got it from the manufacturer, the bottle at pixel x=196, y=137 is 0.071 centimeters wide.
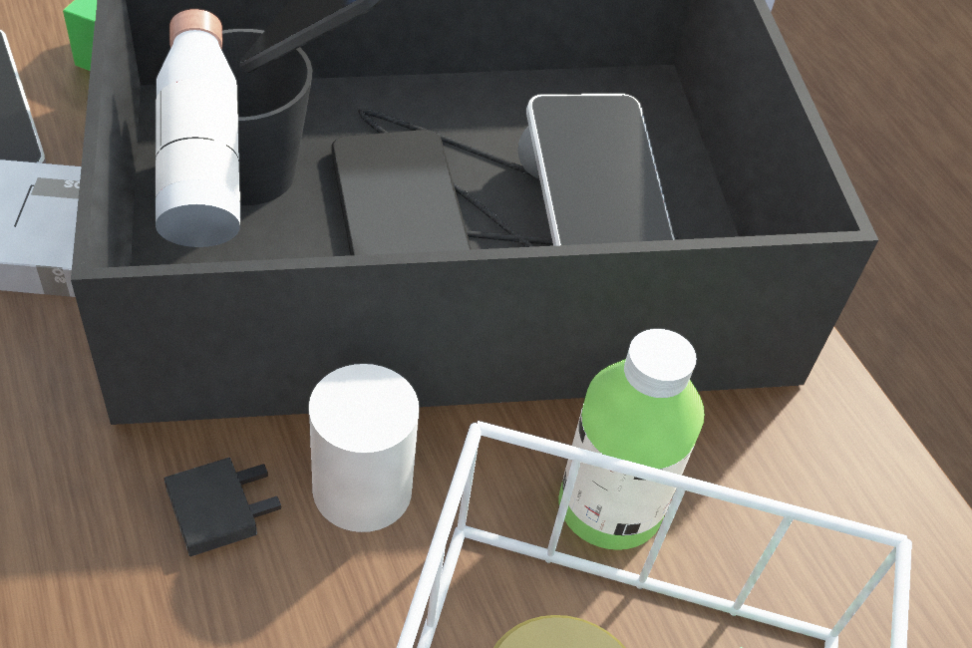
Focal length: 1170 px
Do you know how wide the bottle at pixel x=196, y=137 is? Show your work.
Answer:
0.071 centimeters can't be right, so I'll go by the picture.
Distance ≈ 64.2 cm
Endpoints: (156, 128), (237, 128)
Span in the image = 237 - 156 = 81 px
Actual span = distance * span in the image / focal length = 64.2 * 81 / 1170 = 4.4 cm
